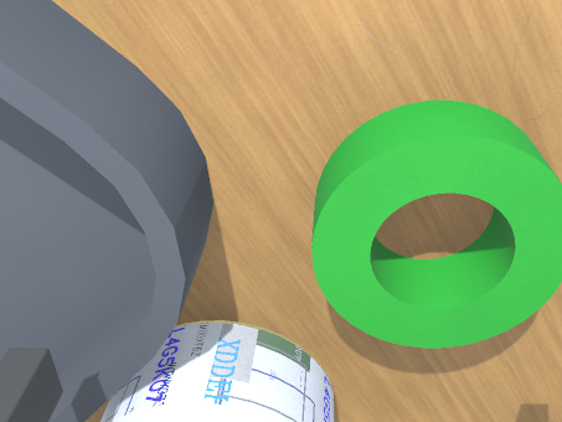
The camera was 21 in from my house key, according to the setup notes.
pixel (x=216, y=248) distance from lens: 6 in.
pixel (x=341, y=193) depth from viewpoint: 4 in.
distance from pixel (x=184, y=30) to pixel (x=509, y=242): 3 in.
